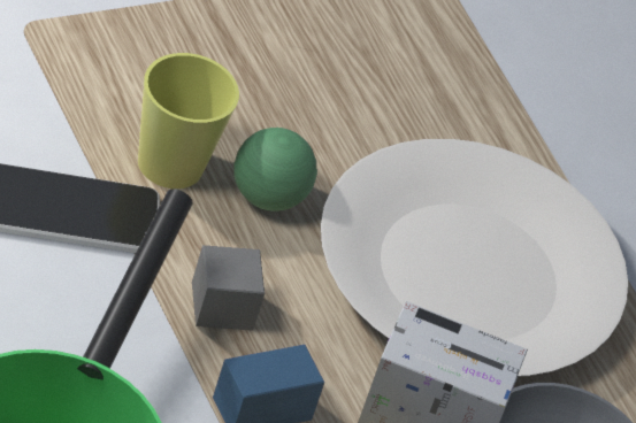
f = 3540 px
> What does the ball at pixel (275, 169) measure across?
~0.06 metres
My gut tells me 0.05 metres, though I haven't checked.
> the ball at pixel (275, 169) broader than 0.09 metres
no
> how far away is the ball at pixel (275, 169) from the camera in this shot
~2.79 metres
